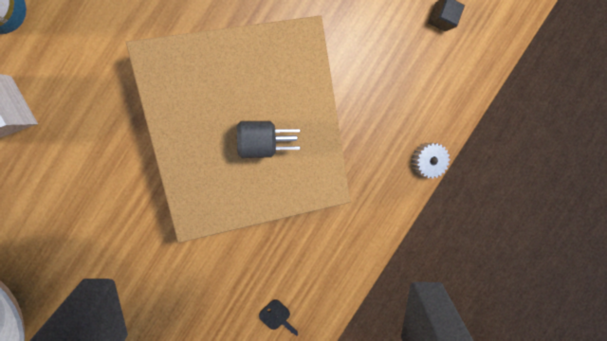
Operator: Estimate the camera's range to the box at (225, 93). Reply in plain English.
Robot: Approximately 0.254 m.
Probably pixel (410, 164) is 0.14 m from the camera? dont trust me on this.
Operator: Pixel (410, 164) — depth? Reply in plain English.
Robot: Its depth is about 0.339 m.
